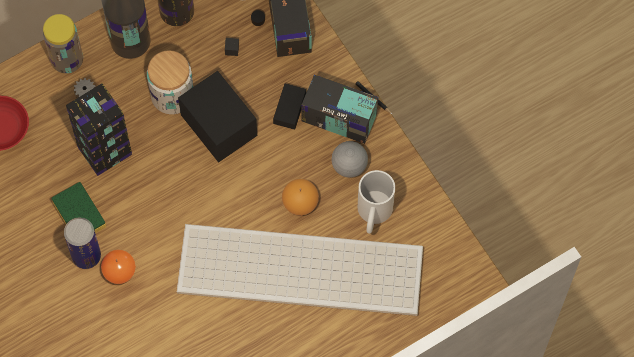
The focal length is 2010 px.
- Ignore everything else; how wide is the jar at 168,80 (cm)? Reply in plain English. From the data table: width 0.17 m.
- According to the information above, 17 cm.
